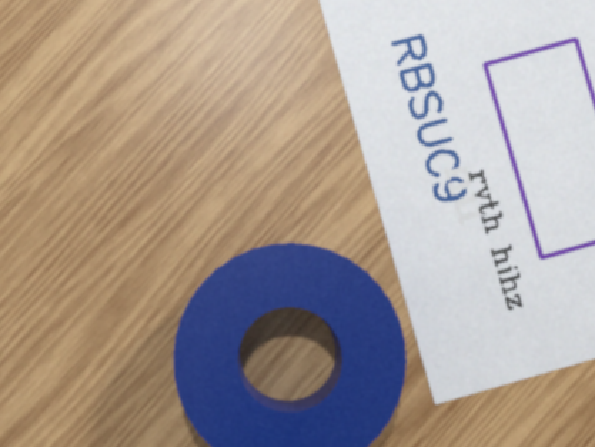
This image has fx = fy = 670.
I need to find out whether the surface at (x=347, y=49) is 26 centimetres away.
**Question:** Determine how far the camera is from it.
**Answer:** About 23.1 centimetres

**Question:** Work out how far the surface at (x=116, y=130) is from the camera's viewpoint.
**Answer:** About 22.5 centimetres

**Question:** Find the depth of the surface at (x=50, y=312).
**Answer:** About 21.9 centimetres

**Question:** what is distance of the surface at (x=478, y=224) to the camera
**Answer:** About 22.8 centimetres

